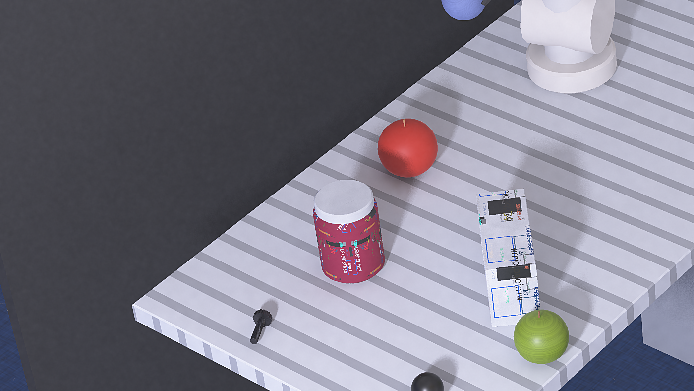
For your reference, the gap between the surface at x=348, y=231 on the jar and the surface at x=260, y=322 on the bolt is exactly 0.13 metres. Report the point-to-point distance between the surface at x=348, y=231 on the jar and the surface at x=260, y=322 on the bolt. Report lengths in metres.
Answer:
0.13 metres
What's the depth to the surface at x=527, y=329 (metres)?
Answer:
2.52 metres
